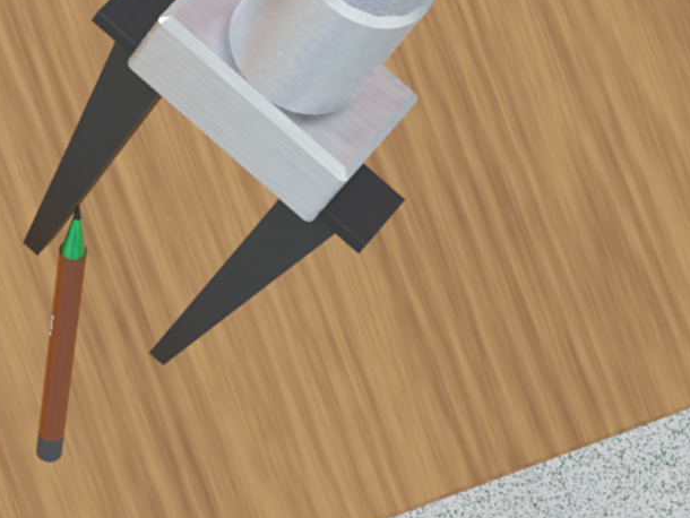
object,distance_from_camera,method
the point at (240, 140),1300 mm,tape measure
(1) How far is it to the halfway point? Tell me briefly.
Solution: It works out to 650 mm.
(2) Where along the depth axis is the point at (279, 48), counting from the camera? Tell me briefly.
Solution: It's 1258 mm away.
